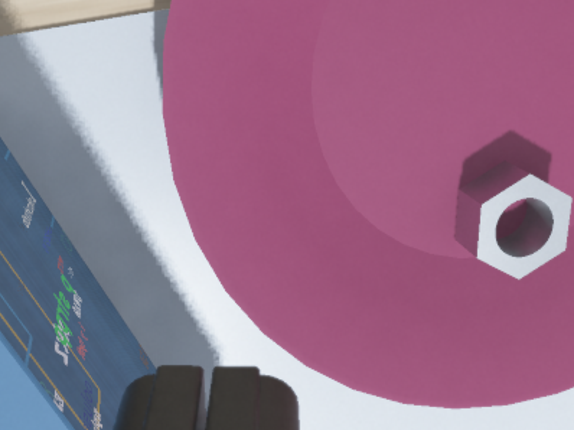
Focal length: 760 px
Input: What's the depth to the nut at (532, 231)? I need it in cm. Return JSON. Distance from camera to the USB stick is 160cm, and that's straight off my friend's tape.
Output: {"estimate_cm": 26.4}
